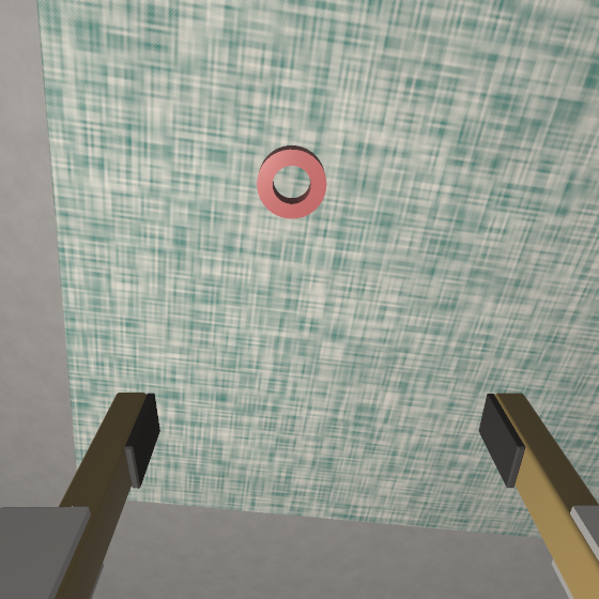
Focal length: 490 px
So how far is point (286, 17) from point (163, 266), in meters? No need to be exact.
0.23 m.
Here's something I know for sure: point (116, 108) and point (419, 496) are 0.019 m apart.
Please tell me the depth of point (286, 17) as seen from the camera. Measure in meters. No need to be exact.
0.37 m.
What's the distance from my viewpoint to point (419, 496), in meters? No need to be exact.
0.6 m.
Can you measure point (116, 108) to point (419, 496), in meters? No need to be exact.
Roughly 0.54 m. The 0.019 m figure must have the wrong number or unit.
